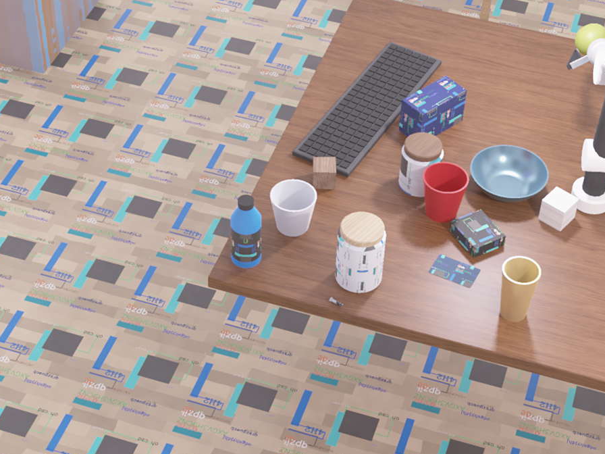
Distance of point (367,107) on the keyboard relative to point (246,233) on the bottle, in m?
0.52 meters.
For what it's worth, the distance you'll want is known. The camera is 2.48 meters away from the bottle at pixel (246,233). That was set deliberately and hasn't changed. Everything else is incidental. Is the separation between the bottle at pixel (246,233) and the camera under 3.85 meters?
Yes.
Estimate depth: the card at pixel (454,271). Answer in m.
2.55 meters.
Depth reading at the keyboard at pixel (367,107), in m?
2.87 meters.
